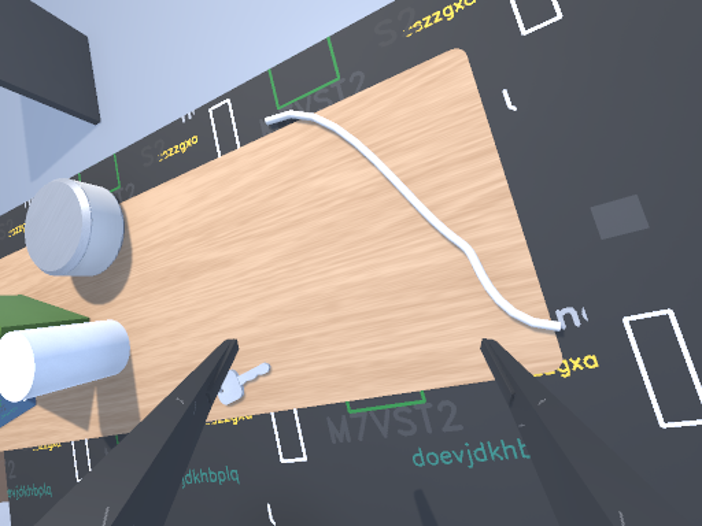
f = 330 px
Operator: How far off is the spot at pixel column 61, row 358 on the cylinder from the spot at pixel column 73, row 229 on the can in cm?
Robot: 10.3 cm
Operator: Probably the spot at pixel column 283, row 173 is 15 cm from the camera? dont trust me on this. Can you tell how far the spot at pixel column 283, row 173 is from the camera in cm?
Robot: 24.5 cm
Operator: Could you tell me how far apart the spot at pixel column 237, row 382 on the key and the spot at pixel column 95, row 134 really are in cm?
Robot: 159 cm
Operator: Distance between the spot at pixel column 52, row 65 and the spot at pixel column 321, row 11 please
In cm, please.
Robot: 103.6 cm
